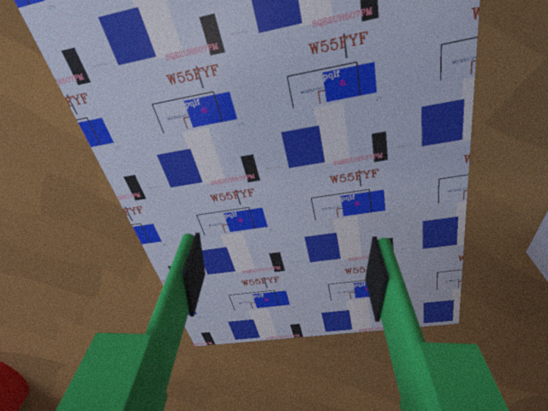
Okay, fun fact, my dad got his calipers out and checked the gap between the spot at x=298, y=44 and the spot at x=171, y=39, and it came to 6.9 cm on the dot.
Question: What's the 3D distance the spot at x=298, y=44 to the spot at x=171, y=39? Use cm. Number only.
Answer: 6.9

